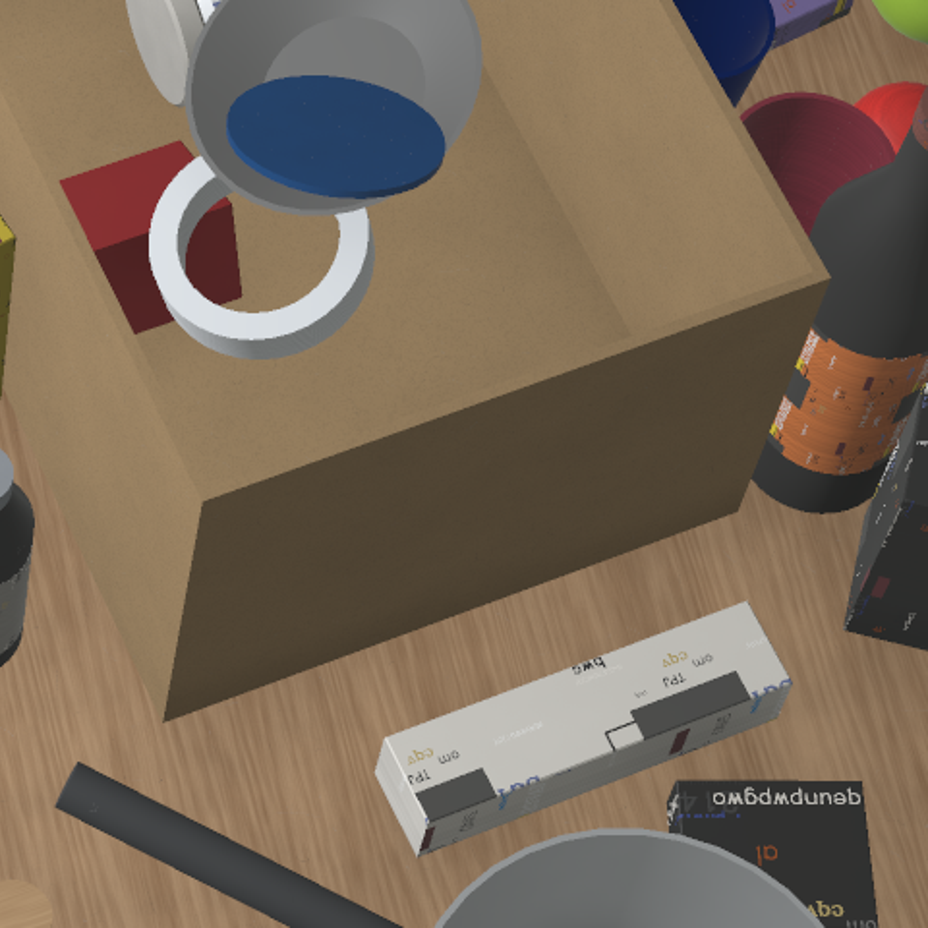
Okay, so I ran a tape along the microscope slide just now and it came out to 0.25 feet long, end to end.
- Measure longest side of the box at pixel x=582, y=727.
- It measures roughly 0.6 feet.
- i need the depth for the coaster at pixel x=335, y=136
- About 6.9 feet from the camera.
